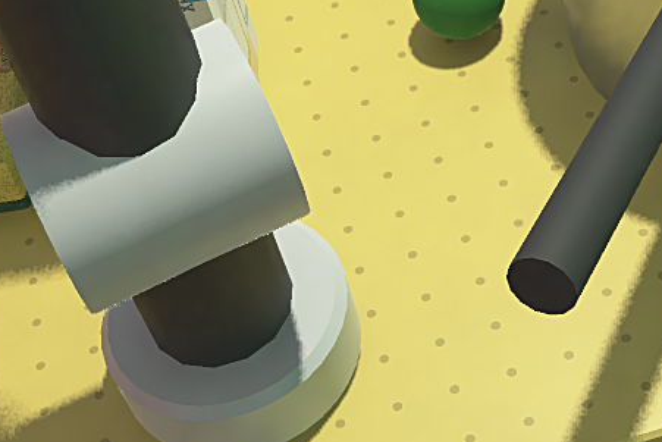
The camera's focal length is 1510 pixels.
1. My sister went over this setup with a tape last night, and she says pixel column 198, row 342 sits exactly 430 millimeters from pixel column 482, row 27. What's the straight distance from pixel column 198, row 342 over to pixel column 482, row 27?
430 millimeters
